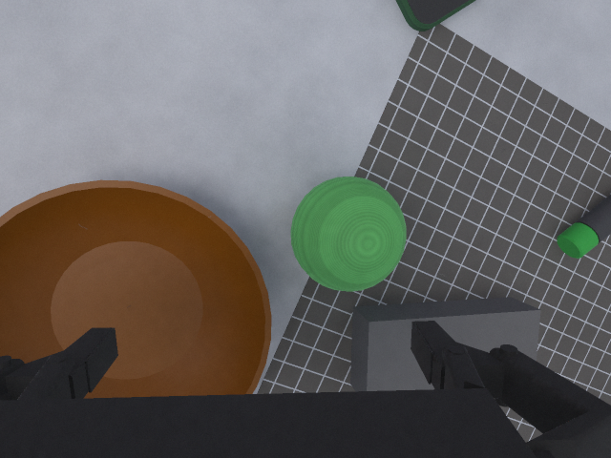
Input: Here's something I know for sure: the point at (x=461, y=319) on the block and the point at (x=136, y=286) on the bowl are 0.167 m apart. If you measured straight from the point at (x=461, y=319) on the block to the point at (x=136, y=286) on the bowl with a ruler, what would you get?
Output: 0.167 m.
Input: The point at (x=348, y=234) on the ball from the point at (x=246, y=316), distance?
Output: Approximately 0.066 m.
